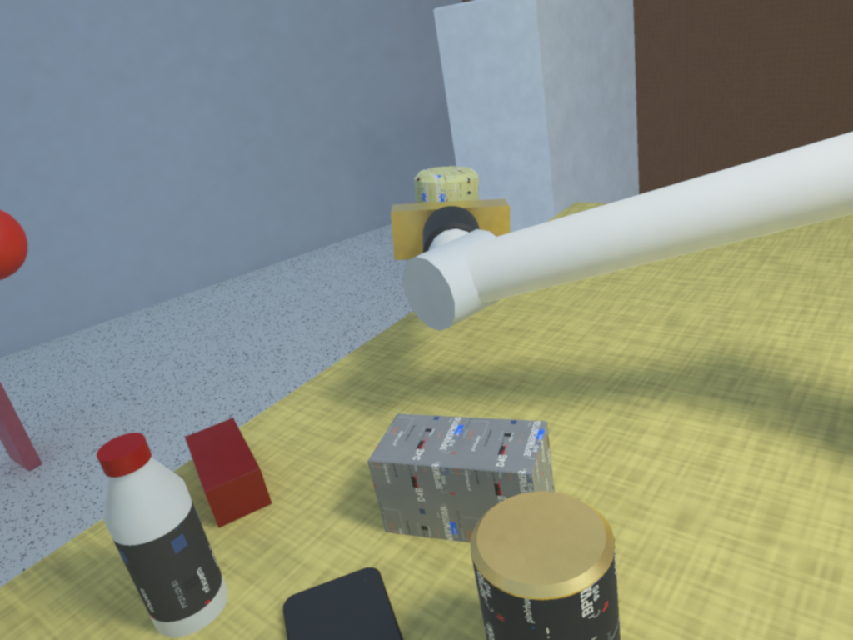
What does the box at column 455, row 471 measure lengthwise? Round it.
14 centimeters.
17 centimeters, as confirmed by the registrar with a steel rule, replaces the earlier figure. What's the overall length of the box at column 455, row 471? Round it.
17 centimeters.
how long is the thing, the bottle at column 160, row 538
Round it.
18 centimeters.
